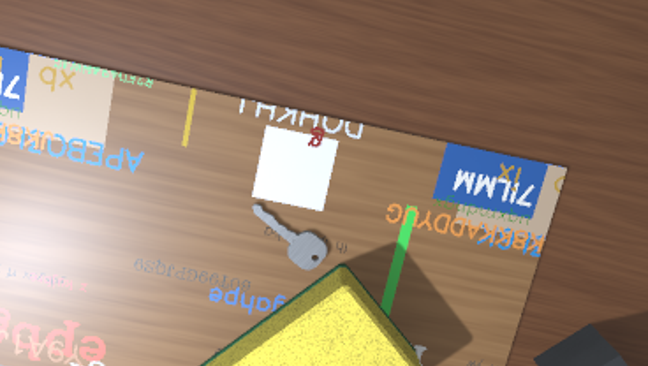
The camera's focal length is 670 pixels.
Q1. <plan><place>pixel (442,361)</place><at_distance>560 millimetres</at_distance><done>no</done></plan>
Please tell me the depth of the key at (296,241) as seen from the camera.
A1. 376 millimetres

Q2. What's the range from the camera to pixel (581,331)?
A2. 397 millimetres

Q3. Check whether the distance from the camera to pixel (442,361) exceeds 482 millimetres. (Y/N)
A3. N

